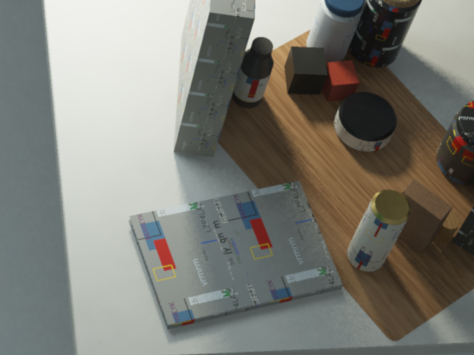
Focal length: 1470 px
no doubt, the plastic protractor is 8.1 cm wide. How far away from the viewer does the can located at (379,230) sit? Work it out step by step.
Actual size: about 5.2 cm
Endpoints: (360, 221), (396, 239)
Size in pixels = sqrt((396 - 360)^2 + (239 - 221)^2) = 40 px
Depth = focal length * actual size / size in pixels = 1470 * 5.2 / 40 = 191.1 cm
